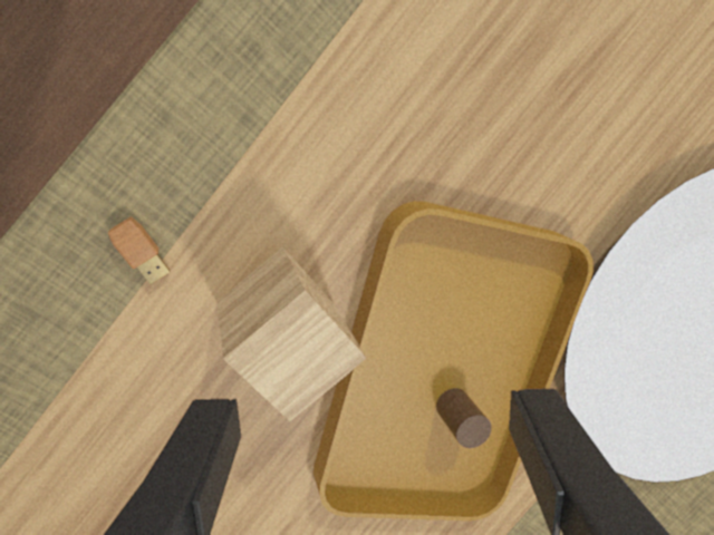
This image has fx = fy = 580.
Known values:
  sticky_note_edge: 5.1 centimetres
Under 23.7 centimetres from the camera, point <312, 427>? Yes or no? No.
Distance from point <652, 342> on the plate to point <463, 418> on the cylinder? About 16.1 centimetres.
